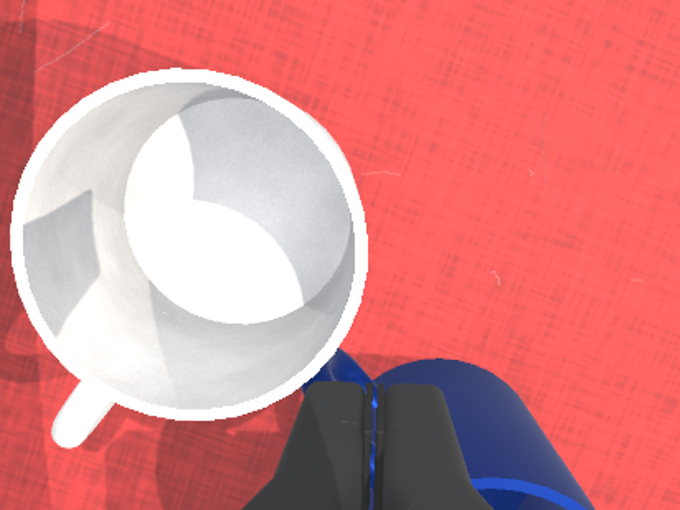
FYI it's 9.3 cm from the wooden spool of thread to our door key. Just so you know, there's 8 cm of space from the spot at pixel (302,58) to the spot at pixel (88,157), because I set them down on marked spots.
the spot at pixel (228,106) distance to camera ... 25.5 cm
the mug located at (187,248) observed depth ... 26.1 cm
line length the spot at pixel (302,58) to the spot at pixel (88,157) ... 8 cm
